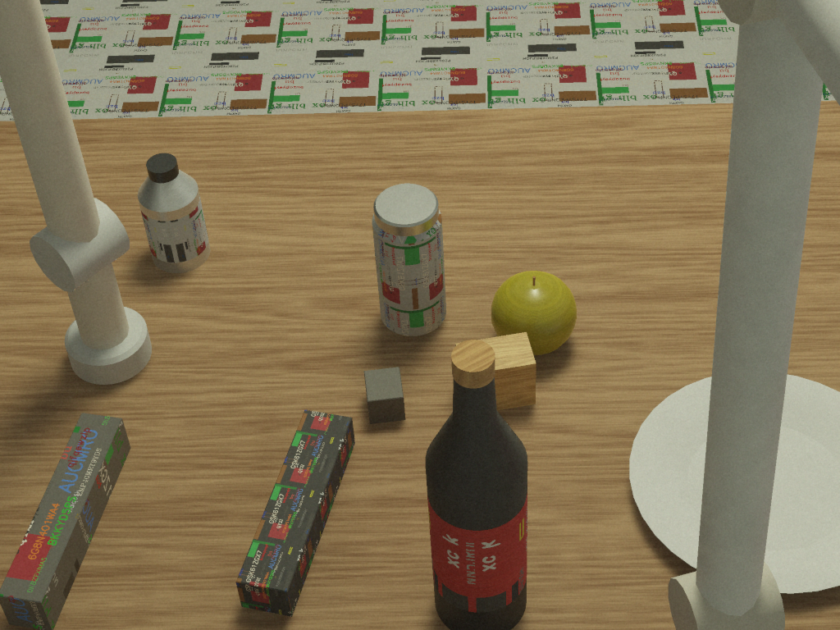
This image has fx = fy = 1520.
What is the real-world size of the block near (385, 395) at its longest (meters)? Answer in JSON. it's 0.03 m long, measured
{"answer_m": 0.03}
